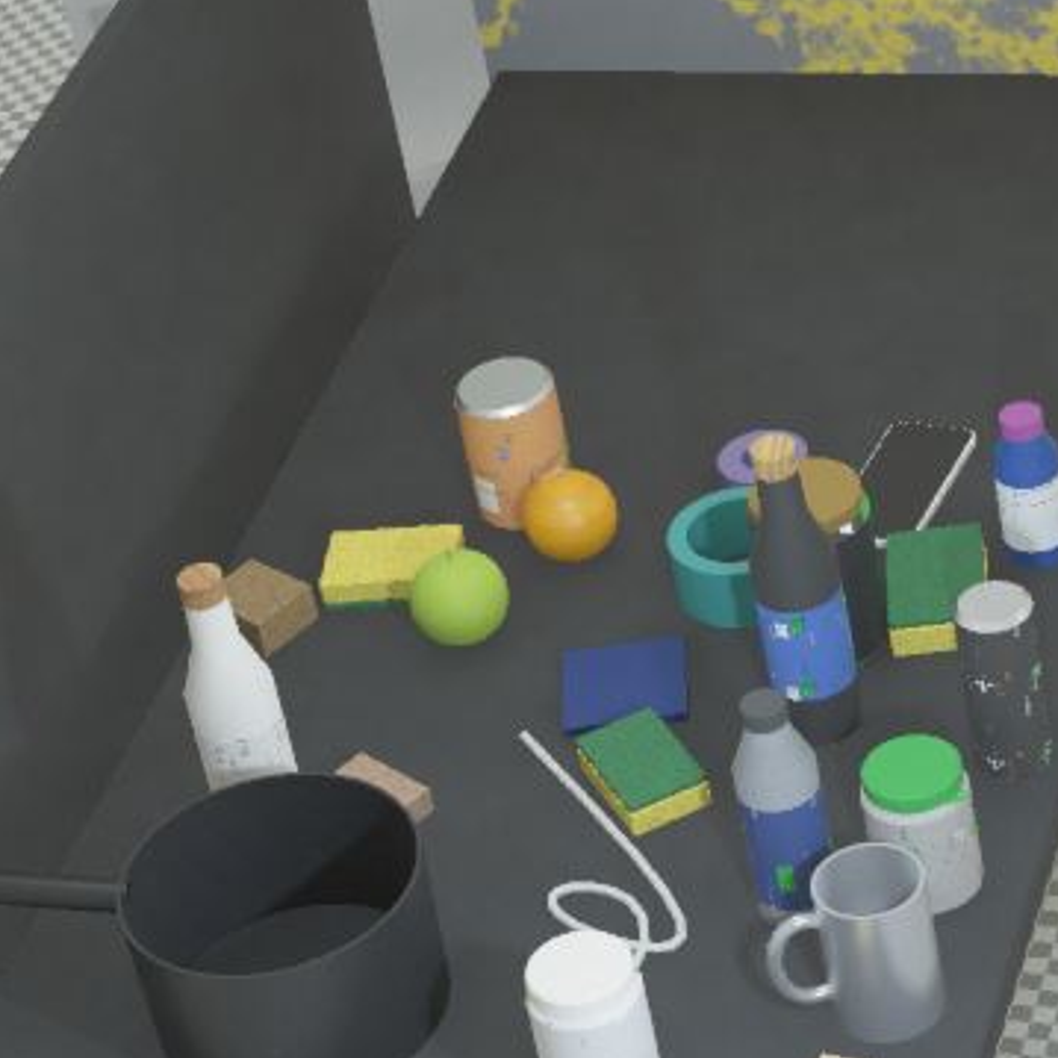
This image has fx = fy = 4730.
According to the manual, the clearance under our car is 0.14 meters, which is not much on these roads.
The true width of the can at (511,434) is 0.07 meters.
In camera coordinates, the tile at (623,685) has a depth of 3.3 meters.
